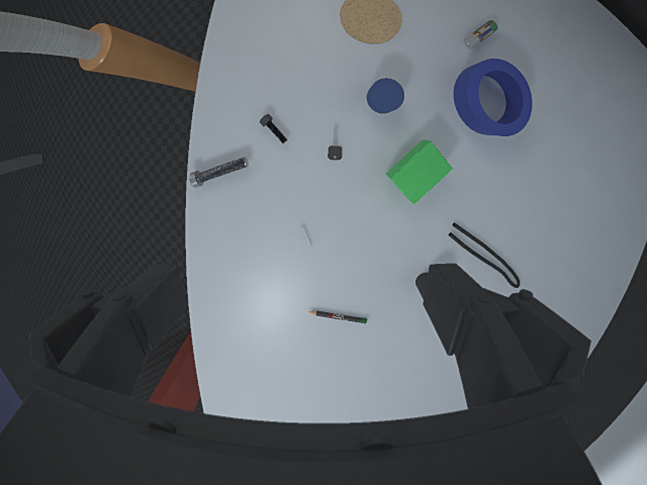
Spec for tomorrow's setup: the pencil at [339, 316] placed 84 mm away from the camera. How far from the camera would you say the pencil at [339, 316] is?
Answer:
around 476 mm
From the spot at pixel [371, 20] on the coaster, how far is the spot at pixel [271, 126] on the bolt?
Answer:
around 210 mm
